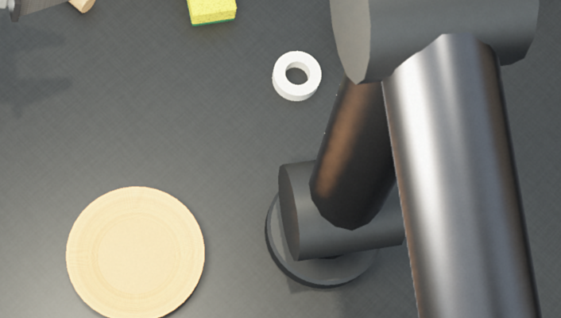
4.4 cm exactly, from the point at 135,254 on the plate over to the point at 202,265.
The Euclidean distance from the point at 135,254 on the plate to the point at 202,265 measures 4.4 cm.
